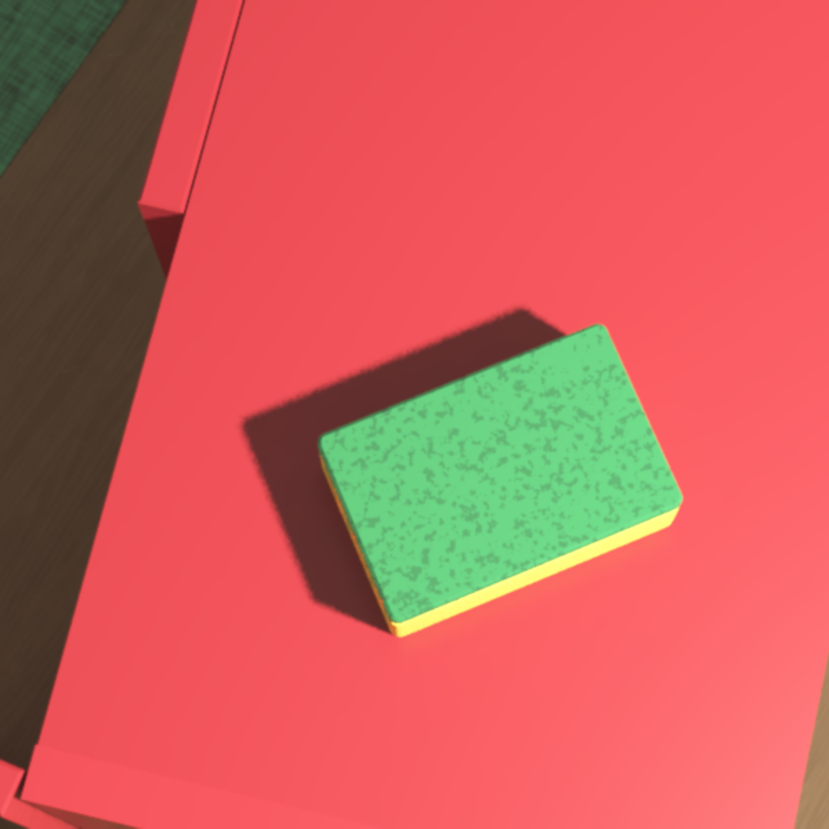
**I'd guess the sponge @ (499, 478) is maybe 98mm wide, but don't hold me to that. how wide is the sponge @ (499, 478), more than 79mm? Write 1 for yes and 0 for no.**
0

